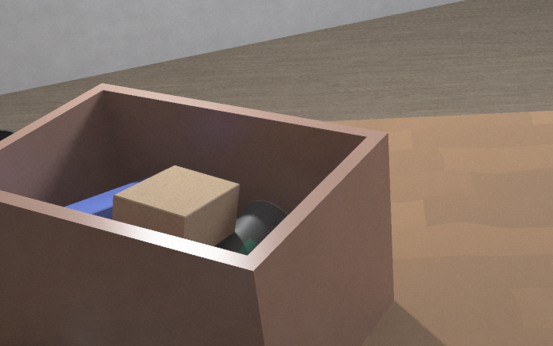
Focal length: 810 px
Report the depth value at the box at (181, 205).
Estimated at 60.2 cm.
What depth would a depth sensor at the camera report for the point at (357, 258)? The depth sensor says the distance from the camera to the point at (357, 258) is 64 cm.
Depth: 64 cm.
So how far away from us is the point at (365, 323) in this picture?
68 cm from the camera.
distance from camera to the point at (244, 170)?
73.5 cm from the camera.
